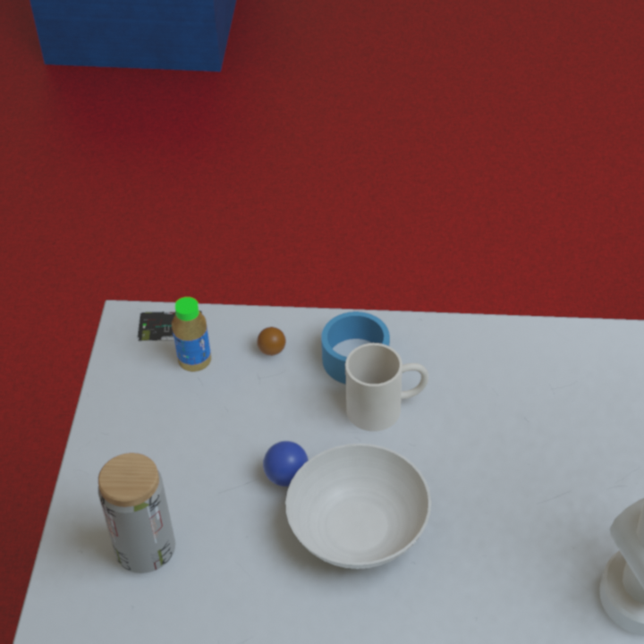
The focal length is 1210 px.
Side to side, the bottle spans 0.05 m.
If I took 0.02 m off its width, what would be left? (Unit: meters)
0.03 m.
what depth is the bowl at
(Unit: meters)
1.71 m.
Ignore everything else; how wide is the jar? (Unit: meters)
0.08 m.
